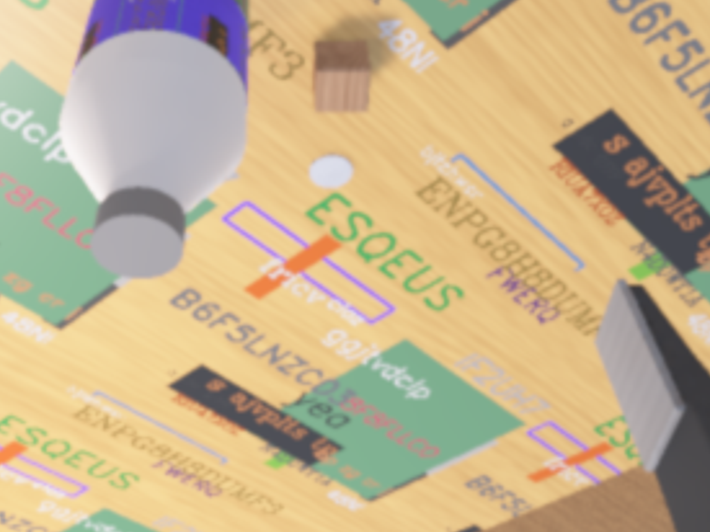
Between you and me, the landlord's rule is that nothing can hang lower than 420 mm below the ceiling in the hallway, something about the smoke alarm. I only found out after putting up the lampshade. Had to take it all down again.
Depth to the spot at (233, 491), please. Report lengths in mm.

773

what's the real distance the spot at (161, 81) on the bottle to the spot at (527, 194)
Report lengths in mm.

301

